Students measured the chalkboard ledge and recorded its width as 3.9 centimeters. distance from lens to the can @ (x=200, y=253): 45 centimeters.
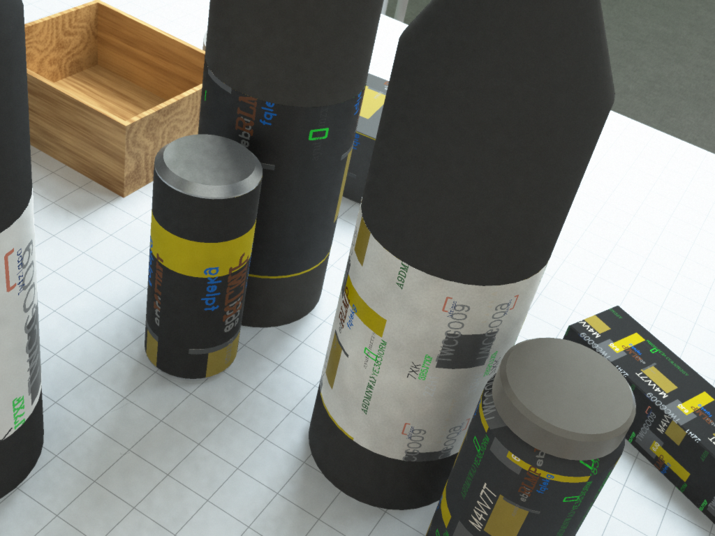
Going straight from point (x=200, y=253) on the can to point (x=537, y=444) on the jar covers 19.5 centimeters.
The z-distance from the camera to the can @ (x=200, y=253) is 45 centimeters.
